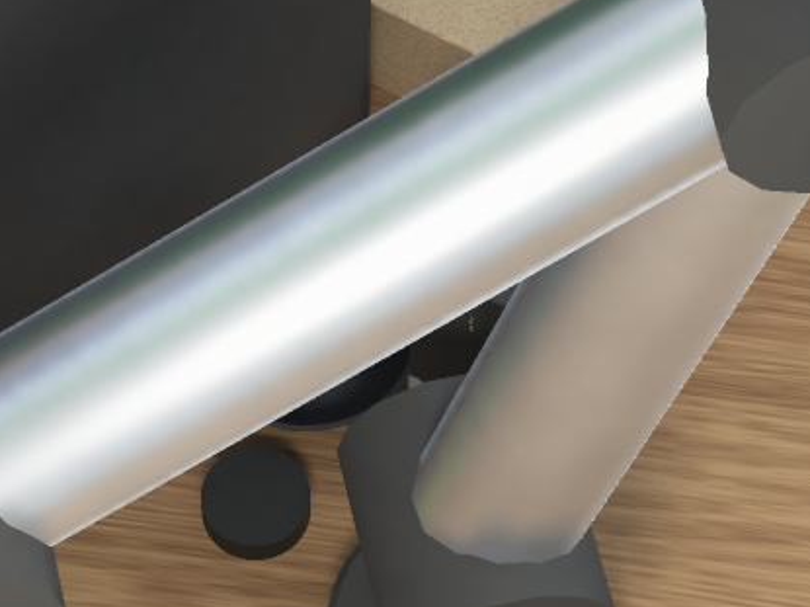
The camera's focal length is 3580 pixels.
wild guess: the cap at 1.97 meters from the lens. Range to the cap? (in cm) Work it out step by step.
Actual size ≈ 4.9 cm
Edges: (202, 503), (309, 503)
Apparent size = 309 − 202 = 107 px
Distance from the camera = focal length × actual size / apparent size = 3580 × 4.9 / 107 = 163.9 cm
